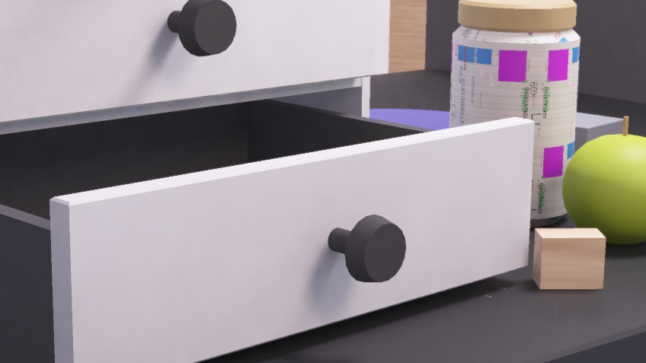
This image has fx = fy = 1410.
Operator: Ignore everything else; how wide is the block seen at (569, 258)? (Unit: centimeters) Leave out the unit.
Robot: 3.3
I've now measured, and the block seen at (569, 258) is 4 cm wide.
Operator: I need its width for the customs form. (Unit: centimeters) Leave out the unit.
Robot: 4
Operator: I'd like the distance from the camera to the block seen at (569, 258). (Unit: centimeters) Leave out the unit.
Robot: 80.4
